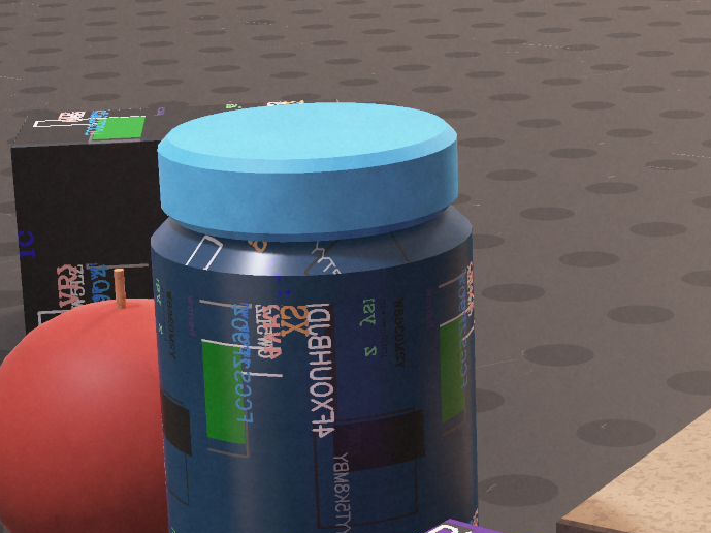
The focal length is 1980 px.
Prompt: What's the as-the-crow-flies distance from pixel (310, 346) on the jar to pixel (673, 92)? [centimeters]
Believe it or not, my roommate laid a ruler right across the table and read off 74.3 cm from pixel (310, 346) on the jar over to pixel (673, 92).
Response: 74.3

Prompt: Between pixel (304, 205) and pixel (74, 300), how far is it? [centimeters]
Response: 33.9

